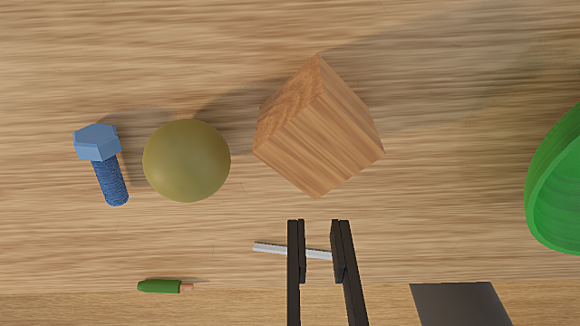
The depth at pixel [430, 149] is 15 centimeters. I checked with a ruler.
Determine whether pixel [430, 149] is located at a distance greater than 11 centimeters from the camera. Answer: yes
